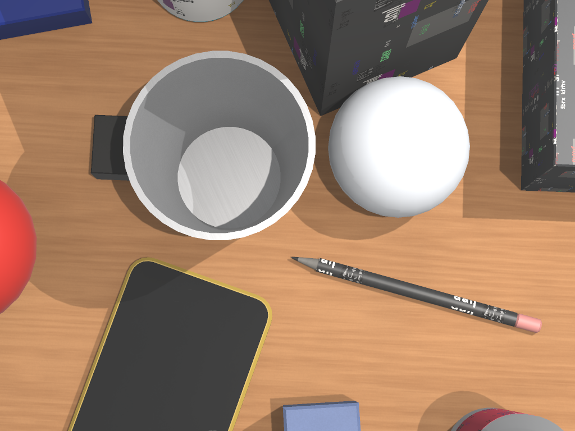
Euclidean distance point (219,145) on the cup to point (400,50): 11 centimeters.
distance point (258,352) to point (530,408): 14 centimeters.
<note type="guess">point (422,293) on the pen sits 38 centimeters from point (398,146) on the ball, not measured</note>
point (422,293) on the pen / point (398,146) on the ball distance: 9 centimeters.
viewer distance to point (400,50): 53 centimeters.
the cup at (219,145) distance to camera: 60 centimeters.
